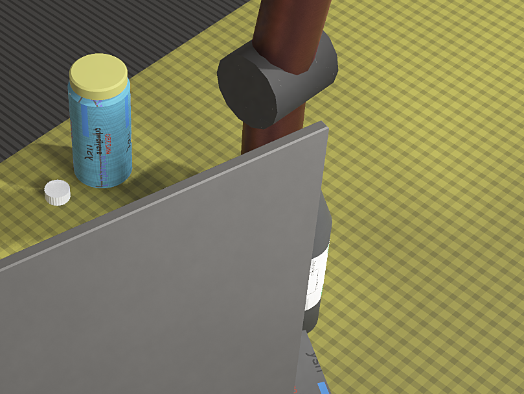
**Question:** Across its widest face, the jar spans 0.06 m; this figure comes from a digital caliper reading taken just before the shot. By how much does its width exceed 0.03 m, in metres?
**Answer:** 0.03

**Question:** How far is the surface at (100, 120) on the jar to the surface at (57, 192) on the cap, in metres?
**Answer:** 0.1

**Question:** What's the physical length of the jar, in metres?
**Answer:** 0.14

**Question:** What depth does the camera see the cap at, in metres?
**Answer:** 1.31

